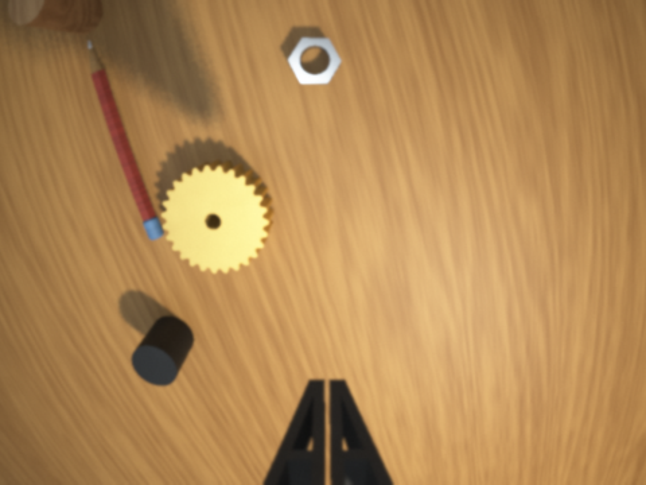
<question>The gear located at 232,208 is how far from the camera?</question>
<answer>7 in.</answer>
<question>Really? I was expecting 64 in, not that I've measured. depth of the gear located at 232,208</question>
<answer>7 in.</answer>
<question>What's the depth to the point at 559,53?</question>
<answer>6 in.</answer>
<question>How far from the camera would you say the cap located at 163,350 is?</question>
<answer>7 in.</answer>
